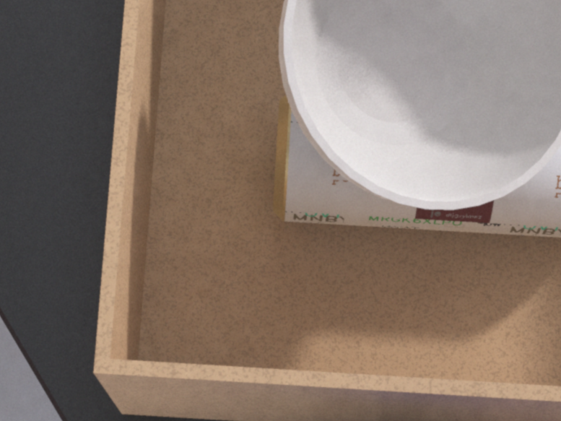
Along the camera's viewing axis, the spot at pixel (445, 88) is 24.3 in out.
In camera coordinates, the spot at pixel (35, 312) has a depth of 25.6 in.
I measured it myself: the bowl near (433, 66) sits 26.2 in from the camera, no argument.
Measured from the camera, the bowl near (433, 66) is 26.2 in away.
